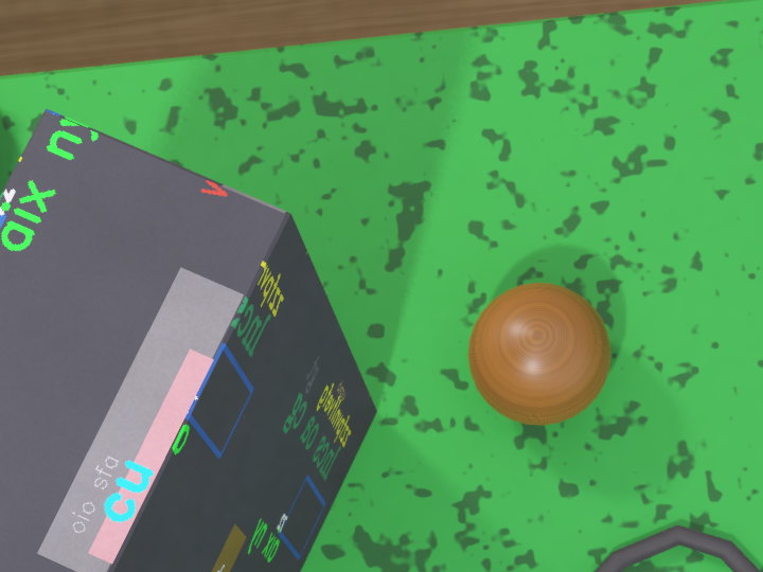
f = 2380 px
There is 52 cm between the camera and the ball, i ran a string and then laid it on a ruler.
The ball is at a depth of 52 cm.
